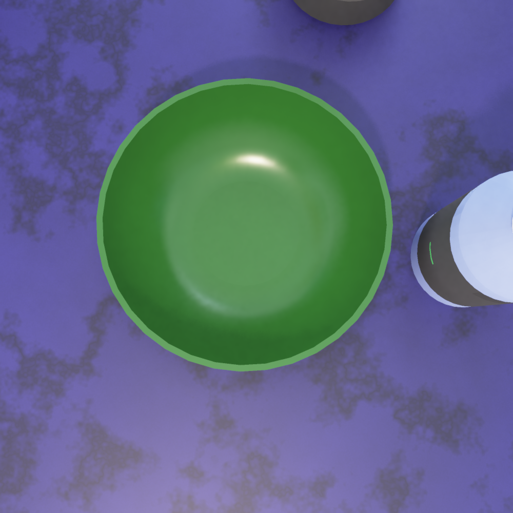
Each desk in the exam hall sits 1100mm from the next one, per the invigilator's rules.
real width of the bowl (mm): 143
